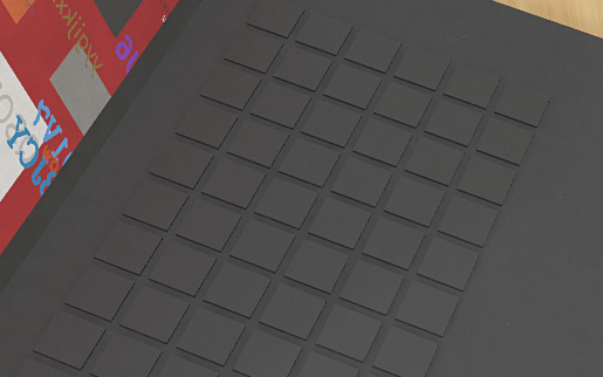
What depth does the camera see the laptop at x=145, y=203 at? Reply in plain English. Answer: About 20.8 inches.
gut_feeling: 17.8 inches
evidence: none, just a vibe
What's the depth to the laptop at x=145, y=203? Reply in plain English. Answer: Its depth is about 20.8 inches.
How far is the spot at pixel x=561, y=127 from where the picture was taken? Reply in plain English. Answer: Its depth is about 22 inches.
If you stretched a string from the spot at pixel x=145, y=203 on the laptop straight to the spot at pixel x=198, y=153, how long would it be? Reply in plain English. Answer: About 1 inch, straight-line.
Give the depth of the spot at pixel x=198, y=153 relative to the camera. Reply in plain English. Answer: Maybe 21.4 inches.
